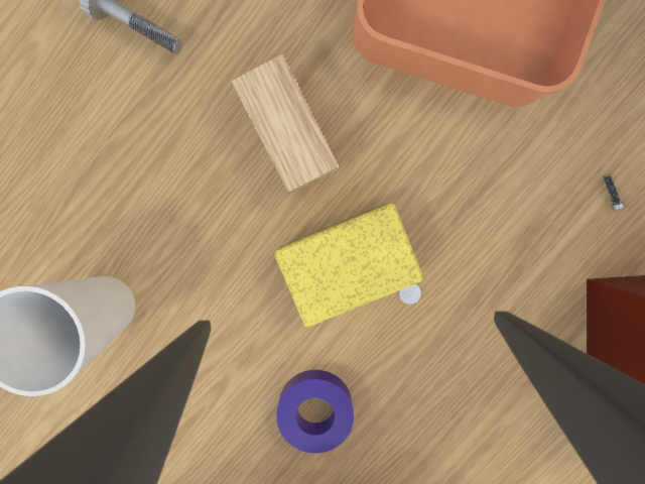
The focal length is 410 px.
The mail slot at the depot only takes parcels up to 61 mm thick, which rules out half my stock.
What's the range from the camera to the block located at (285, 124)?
292 mm.
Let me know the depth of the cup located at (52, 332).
312 mm.
